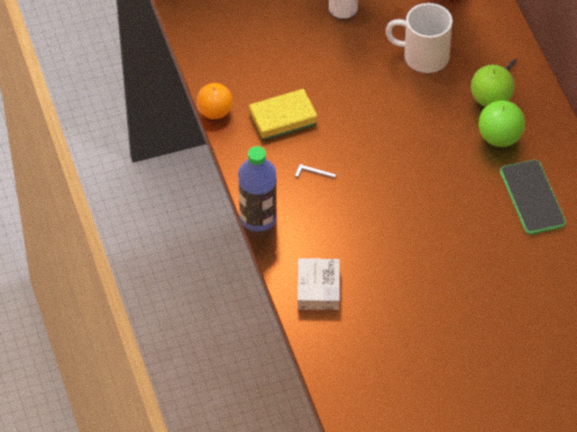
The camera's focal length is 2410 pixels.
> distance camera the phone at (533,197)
422 cm
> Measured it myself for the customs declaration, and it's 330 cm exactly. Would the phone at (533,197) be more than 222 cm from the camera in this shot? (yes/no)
yes
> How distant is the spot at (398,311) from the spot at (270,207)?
22 cm
